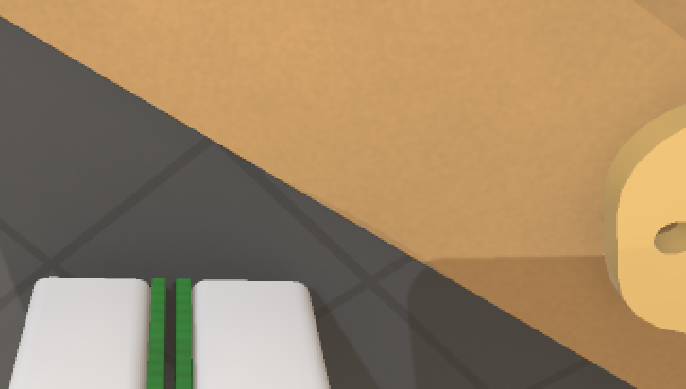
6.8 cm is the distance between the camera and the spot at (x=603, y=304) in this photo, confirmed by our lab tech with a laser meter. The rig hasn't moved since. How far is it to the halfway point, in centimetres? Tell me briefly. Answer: That comes to 3.4 cm.
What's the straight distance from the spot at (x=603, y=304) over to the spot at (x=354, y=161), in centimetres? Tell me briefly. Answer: It comes to 2.4 cm.
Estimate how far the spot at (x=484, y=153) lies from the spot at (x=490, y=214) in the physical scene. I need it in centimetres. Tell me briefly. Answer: I get 0.5 cm.
